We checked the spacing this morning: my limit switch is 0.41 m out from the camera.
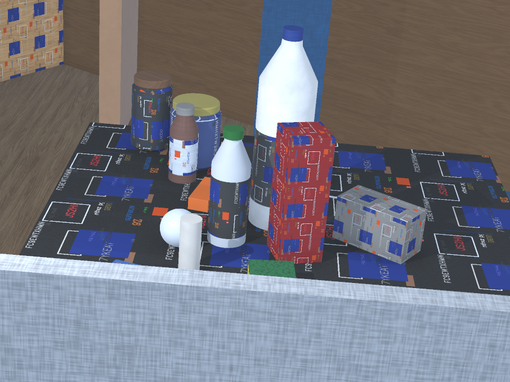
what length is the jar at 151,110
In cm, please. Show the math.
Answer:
Distance from the camera ≈ 177.6 cm
Edges: (151, 151), (152, 70)
Span in pixels = sqrt((152 - 151)^2 + (151 - 70)^2) = 81 px
Focal length ≈ 1000 px
True span = distance from the camera * span in pixels / focal length = 177.6 * 81 / 1000 = 14.4 cm
